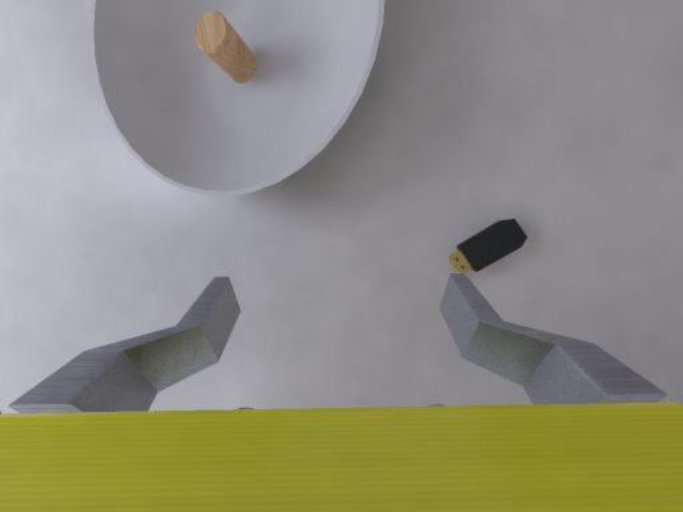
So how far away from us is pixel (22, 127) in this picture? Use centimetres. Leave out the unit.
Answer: 23.6
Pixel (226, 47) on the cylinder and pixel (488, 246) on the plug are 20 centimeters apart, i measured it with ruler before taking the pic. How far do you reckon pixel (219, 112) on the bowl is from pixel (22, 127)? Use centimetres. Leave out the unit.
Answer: 22.1
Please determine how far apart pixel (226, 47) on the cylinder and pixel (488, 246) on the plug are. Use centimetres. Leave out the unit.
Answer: 20
